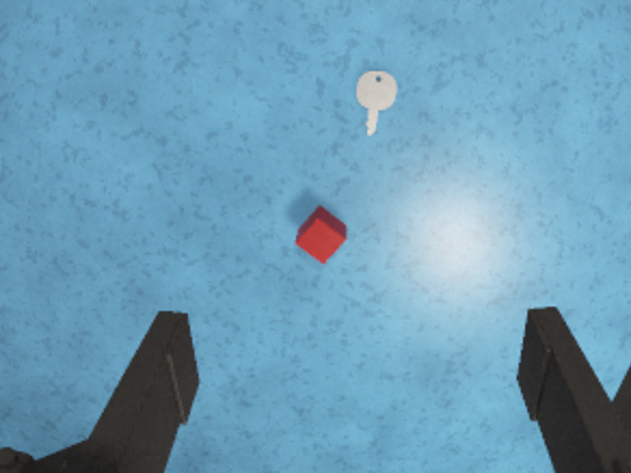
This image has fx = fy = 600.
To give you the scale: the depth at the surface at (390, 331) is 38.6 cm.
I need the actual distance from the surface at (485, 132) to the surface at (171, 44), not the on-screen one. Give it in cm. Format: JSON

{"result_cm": 18.5}

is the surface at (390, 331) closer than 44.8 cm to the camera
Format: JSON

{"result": true}

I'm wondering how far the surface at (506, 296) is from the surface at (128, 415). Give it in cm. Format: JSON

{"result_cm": 31.9}

